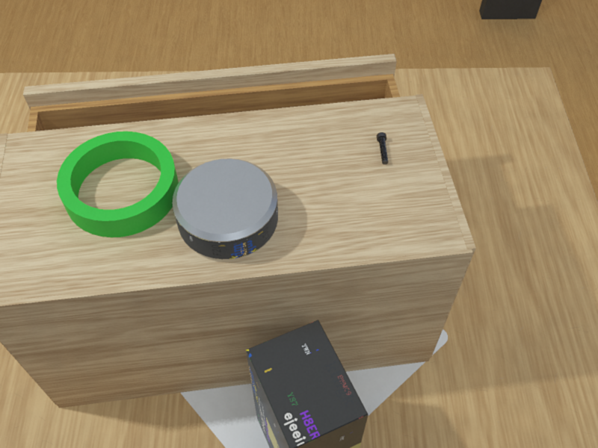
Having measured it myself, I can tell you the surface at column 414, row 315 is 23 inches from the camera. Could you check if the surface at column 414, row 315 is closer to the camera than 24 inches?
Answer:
Yep
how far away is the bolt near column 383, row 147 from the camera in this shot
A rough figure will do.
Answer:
22 inches
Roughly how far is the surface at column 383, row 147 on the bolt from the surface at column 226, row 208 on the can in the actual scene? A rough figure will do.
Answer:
6 inches
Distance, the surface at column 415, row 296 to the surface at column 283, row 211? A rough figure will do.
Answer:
5 inches
